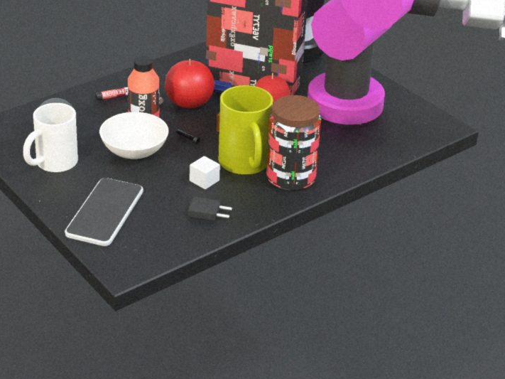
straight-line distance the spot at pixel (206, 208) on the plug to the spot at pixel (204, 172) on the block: 7 cm
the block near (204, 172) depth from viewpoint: 171 cm
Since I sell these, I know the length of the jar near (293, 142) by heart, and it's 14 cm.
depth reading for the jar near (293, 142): 163 cm
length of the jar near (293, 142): 14 cm
